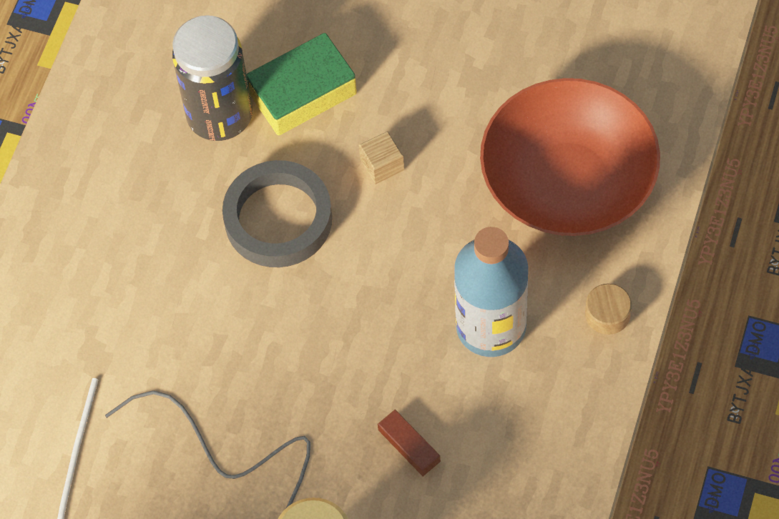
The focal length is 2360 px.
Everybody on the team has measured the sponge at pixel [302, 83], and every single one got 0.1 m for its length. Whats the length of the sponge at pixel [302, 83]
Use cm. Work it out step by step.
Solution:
Actual size: about 10.0 cm (given)
There's nothing to calculate: the length is 10.0 cm.
